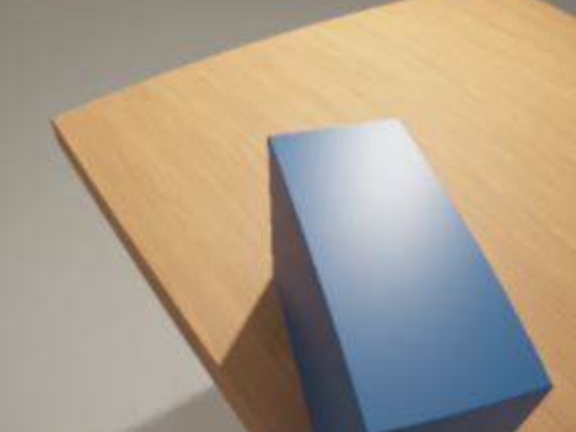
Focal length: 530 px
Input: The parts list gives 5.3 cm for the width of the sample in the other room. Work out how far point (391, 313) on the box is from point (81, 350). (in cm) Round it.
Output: The distance from point (391, 313) on the box to point (81, 350) is 118 cm.
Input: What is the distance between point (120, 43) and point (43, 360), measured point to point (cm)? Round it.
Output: As the crow flies, point (120, 43) to point (43, 360) is 174 cm.
